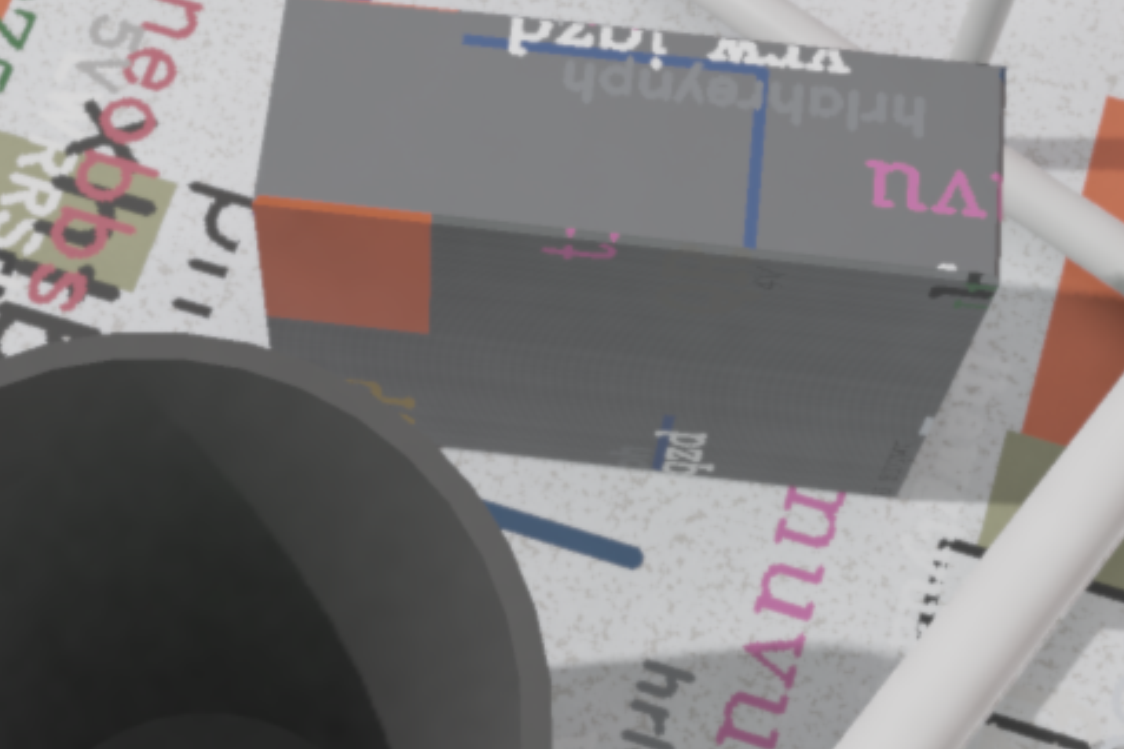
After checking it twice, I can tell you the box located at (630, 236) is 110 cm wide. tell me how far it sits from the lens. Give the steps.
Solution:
110 cm can't be right, so I'll go by the picture.
Actual size ≈ 8.5 cm
Endpoints: (254, 210), (997, 286)
Size in the image = √((997 − 254)² + (286 − 210)²) = 747 px
Focal length ≈ 2600 px
Distance = focal length × actual size ÷ size in the image = 2600 × 8.5 ÷ 747 = 29.6 cm
